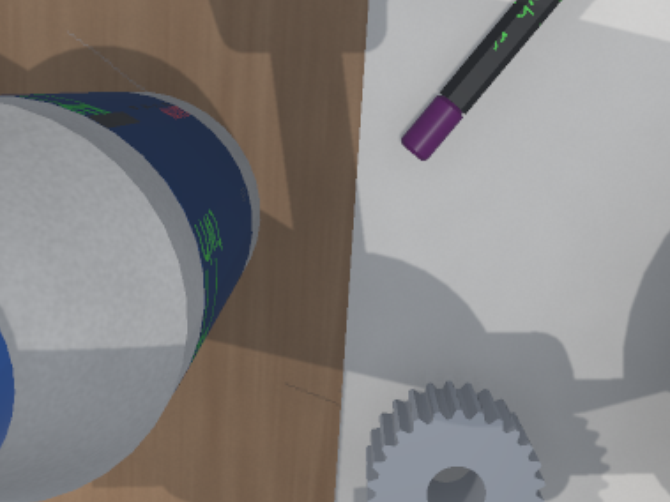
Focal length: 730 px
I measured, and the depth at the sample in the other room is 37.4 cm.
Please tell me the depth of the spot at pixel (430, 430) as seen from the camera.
16.7 cm

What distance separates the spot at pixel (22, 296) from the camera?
7.8 cm

